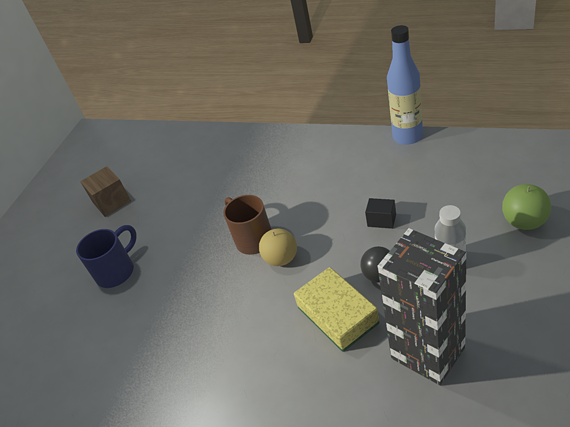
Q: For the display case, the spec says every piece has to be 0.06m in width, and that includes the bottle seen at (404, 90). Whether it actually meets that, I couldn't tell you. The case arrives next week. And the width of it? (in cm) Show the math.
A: Depth ~ 110.6 cm
Edge pixels: (388, 86), (420, 83)
Apparent size = sqrt((420 - 388)**2 + (86 - 83)**2) = 32 px
Focal length ~ 610 px
Physical size = depth * apparent size / focal length = 110.6 * 32 / 610 = 5.8 cm
